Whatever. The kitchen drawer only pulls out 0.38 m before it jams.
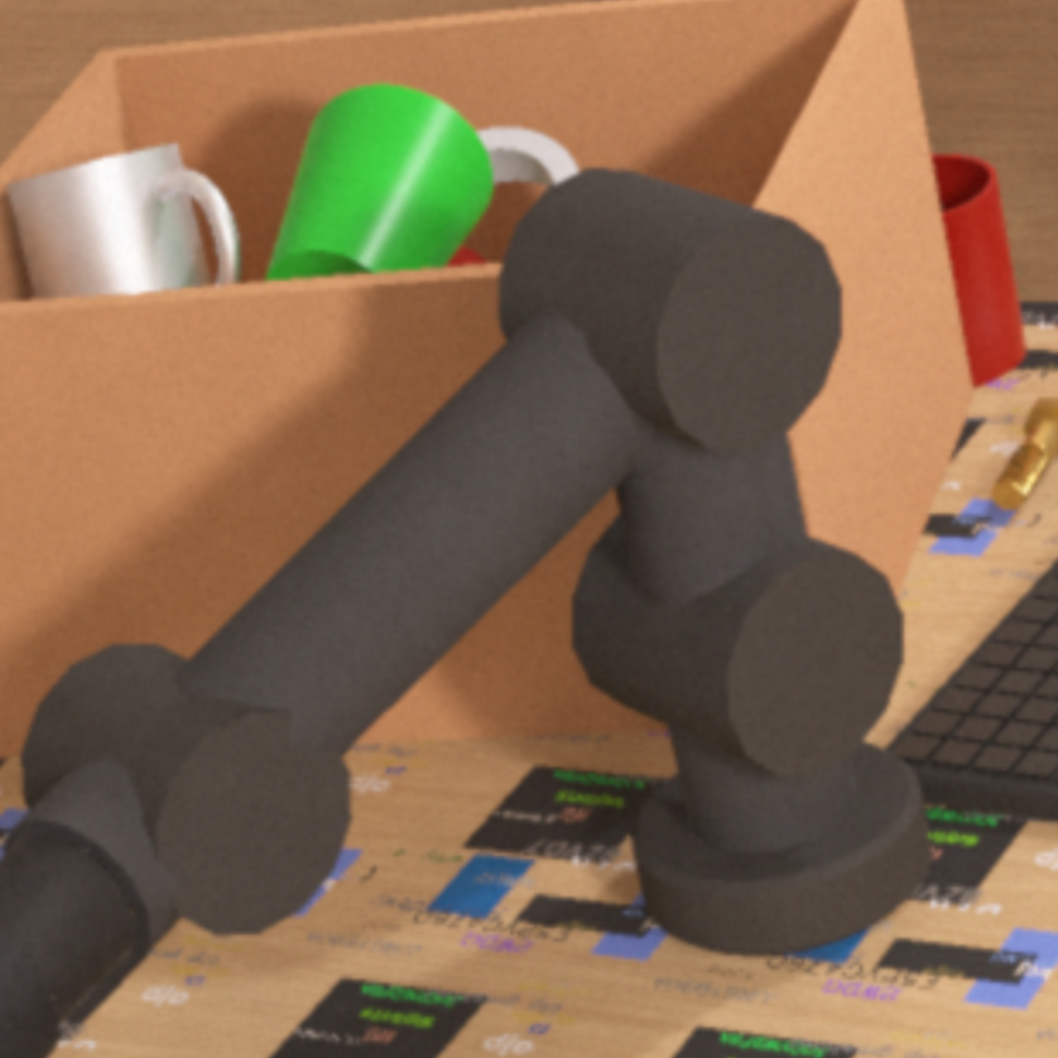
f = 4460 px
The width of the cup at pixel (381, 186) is 0.09 m.
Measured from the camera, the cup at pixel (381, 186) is 1.94 m away.
